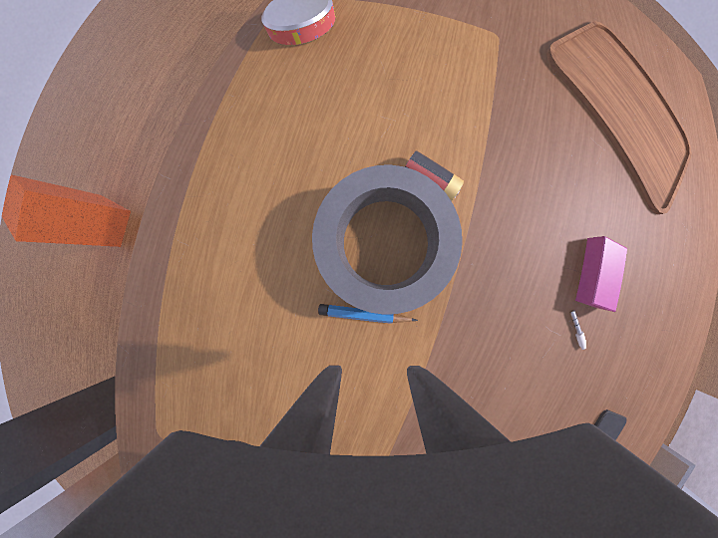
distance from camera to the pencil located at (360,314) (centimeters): 25
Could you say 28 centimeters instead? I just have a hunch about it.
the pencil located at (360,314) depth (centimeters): 25
